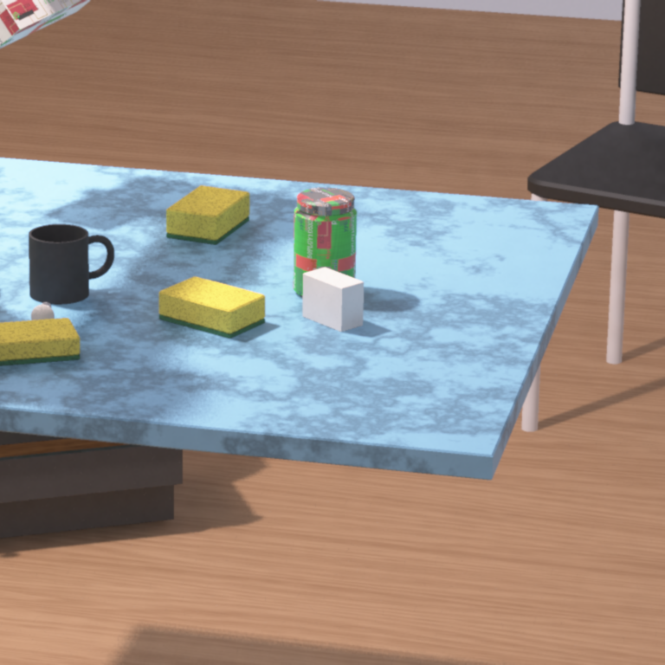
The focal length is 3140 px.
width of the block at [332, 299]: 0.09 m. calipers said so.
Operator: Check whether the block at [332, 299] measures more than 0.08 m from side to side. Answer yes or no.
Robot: Yes.
